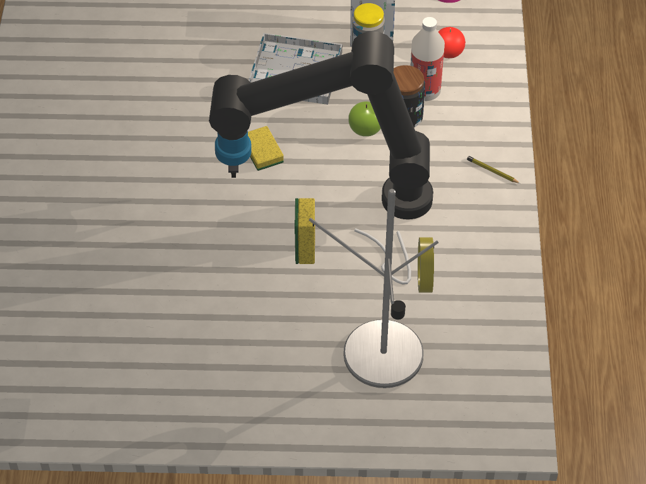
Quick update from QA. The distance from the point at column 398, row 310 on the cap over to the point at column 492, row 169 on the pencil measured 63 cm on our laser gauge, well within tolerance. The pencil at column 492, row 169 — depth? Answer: 282 cm
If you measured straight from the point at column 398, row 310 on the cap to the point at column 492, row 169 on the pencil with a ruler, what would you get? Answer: 63 cm
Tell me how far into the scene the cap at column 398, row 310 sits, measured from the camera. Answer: 226 cm
